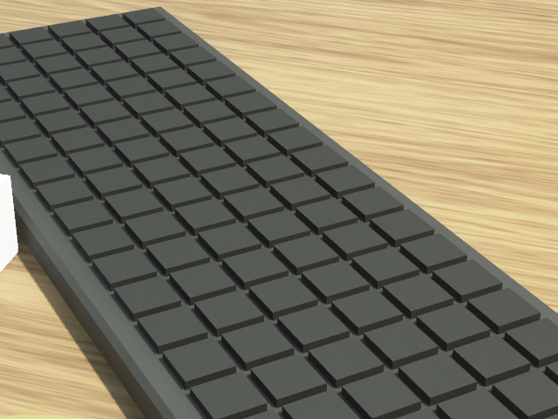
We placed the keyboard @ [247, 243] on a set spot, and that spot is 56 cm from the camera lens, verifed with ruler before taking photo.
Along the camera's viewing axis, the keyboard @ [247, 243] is 56 cm out.
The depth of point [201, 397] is 46.2 cm.
